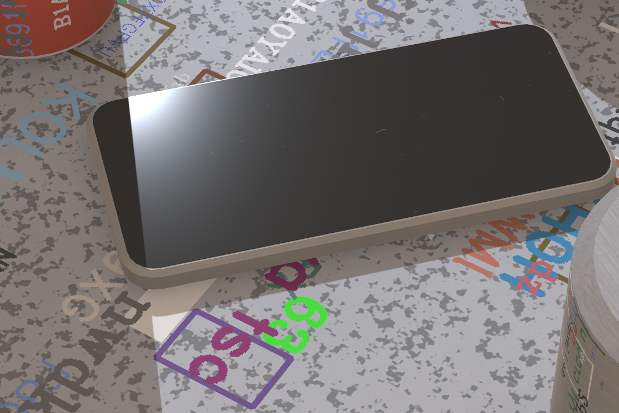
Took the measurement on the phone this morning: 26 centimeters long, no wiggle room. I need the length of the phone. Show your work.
True span = 26.0 cm (from the question)
So the length is 26.0 cm.
